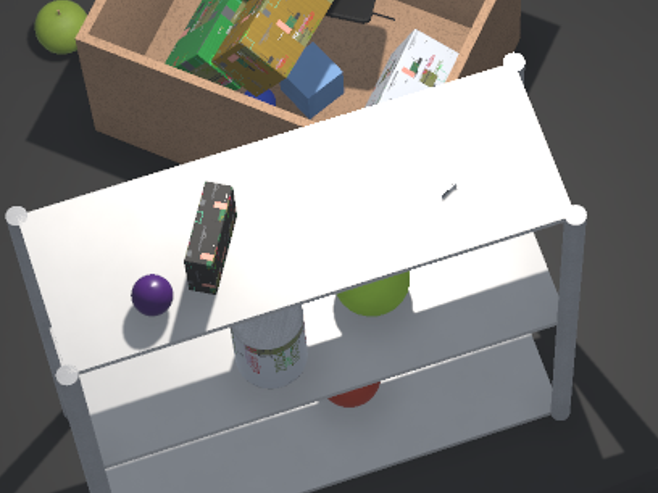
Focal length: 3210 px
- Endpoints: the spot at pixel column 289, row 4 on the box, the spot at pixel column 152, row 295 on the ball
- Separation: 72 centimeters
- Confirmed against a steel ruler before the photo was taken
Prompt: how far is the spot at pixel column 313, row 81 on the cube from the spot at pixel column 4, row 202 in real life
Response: about 46 centimeters

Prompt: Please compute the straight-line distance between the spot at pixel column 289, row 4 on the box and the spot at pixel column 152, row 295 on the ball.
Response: 72 centimeters

